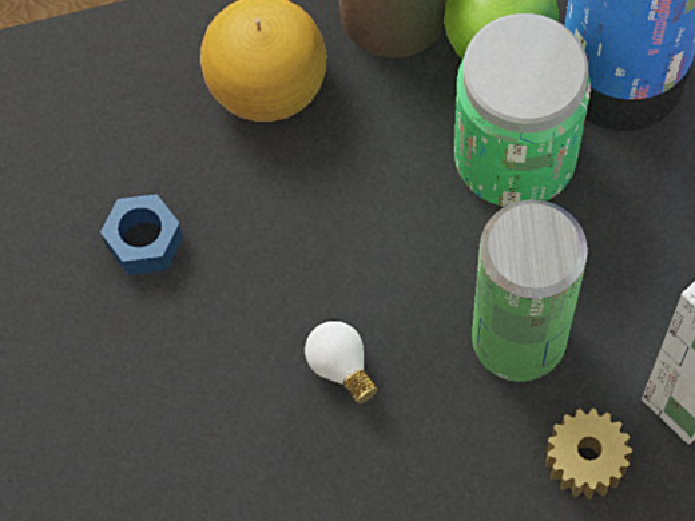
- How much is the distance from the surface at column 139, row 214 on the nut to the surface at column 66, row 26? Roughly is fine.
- 14 centimetres
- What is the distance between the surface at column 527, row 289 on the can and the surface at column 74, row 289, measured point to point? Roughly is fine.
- 29 centimetres
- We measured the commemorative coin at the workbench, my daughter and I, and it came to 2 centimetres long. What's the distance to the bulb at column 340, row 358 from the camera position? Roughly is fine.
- 96 centimetres
